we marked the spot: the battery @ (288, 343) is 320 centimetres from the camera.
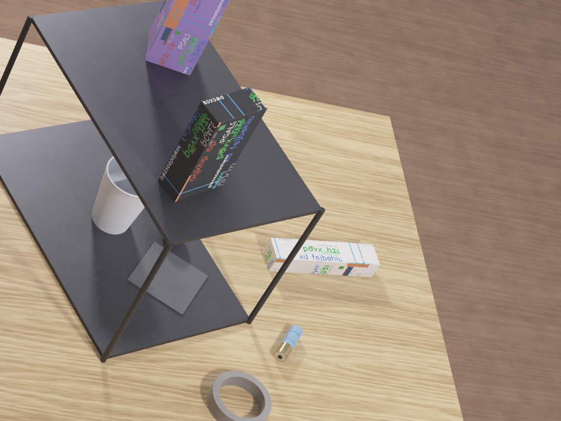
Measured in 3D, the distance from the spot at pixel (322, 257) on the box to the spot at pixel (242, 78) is 181 centimetres.
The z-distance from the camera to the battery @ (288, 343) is 320 centimetres.
